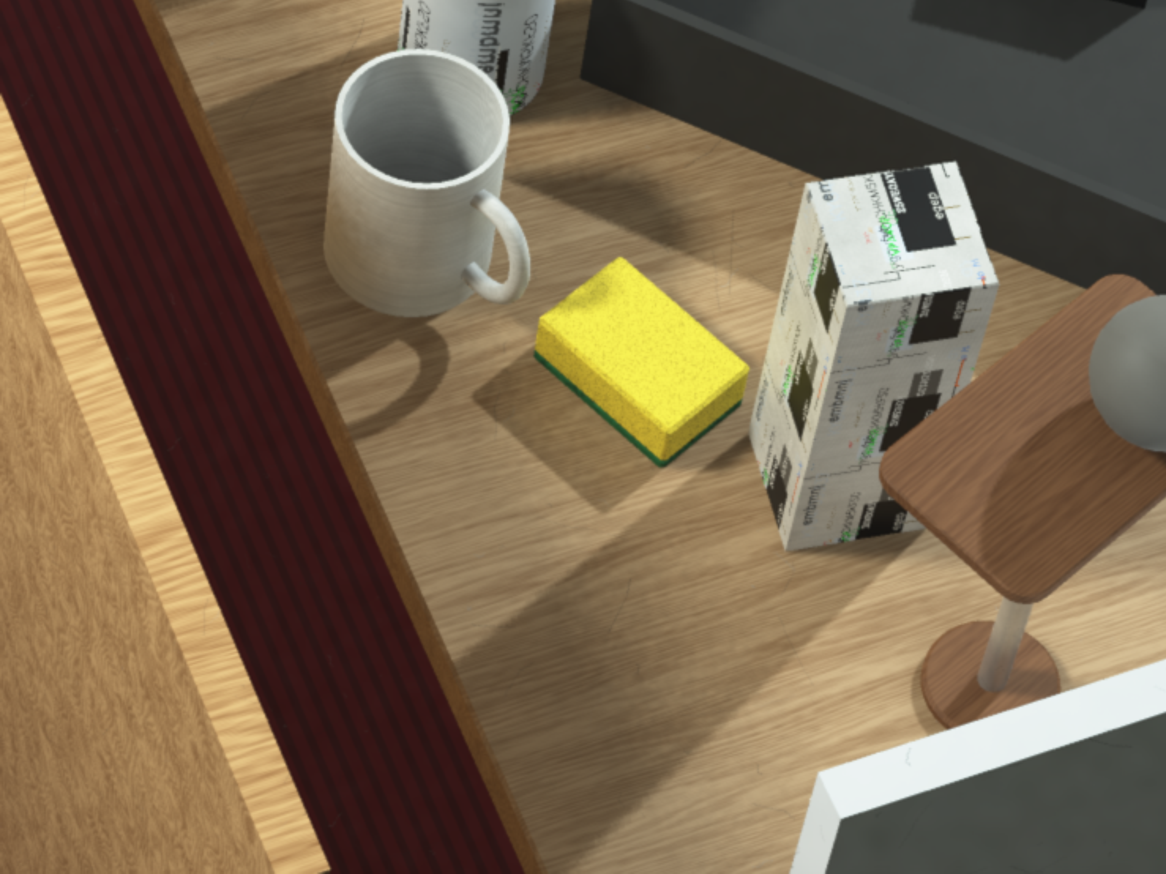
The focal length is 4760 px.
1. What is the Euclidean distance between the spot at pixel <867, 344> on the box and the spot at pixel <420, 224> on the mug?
0.8 feet
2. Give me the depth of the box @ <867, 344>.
6.9 feet
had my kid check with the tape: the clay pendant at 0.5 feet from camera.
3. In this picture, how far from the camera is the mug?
7.3 feet
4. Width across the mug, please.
0.3 feet
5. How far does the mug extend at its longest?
0.4 feet
